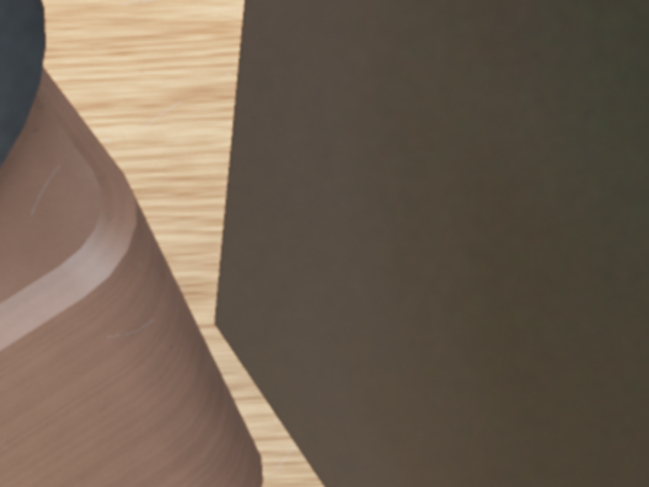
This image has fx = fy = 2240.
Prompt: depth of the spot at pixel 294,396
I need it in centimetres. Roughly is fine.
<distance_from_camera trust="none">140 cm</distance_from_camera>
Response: 49

